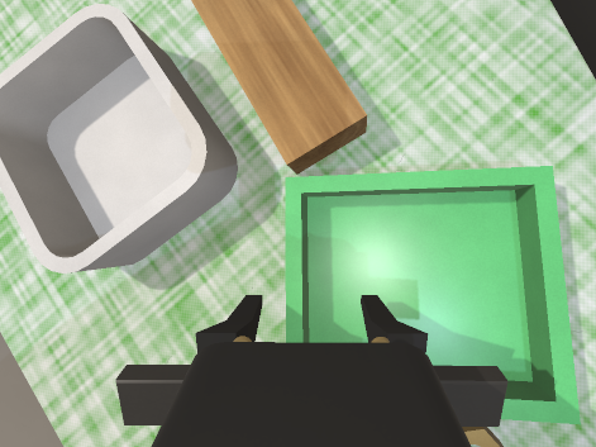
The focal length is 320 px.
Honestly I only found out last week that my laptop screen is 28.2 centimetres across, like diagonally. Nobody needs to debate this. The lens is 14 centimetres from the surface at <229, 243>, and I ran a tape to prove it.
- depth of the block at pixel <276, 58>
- The depth is 11.8 centimetres.
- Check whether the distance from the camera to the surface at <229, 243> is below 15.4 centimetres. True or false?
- true
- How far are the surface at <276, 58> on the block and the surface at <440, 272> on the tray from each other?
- I get 10.3 centimetres.
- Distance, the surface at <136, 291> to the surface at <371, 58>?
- Straight line: 14.5 centimetres.
